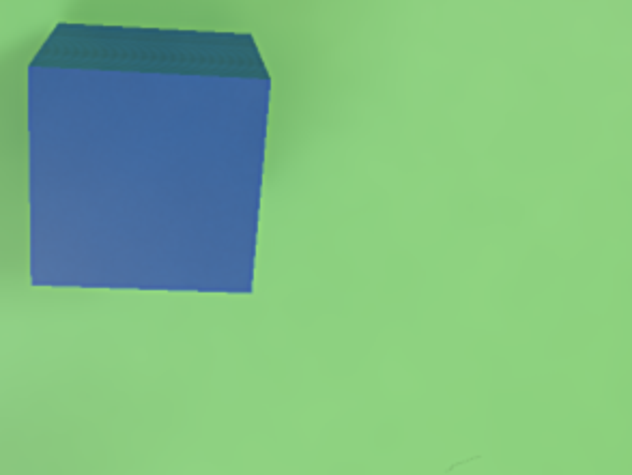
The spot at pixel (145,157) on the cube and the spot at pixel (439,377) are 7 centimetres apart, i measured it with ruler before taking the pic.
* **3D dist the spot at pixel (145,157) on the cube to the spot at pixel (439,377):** 7 centimetres.
